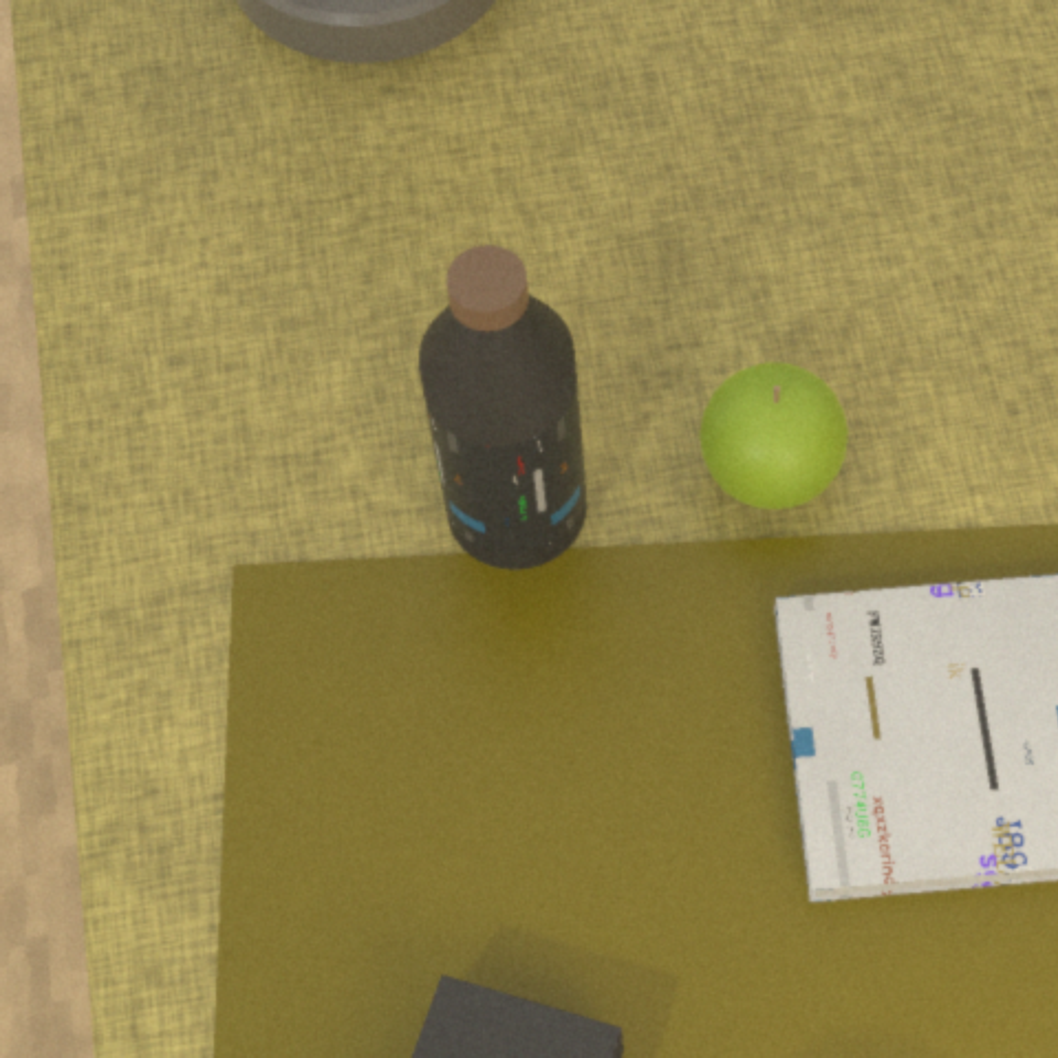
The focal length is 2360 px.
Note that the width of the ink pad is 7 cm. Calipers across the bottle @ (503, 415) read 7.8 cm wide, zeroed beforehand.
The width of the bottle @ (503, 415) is 7.8 cm.
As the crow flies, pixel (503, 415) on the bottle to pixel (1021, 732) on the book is 32.7 cm.
